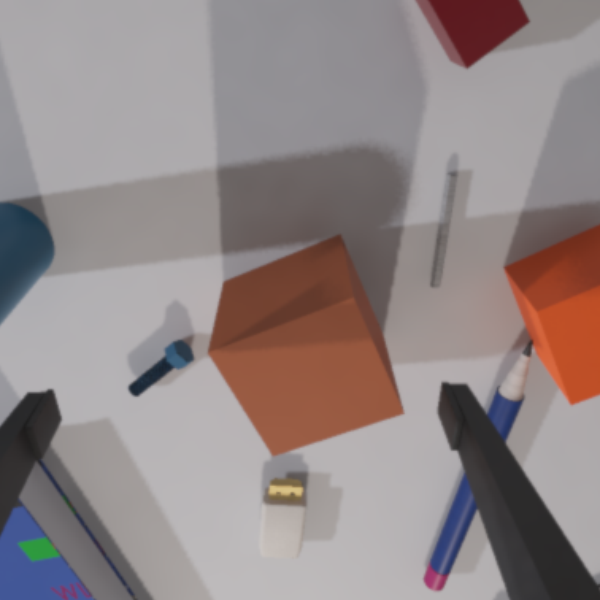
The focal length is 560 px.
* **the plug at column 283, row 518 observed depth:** 0.242 metres
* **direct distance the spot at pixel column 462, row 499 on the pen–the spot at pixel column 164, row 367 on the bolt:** 0.139 metres
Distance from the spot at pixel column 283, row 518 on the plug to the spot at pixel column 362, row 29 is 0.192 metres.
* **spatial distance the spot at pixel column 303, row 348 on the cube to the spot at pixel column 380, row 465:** 0.108 metres
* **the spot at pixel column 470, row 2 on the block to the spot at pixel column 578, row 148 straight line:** 0.063 metres
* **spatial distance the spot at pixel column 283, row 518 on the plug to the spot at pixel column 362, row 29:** 0.192 metres
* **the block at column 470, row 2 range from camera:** 0.141 metres
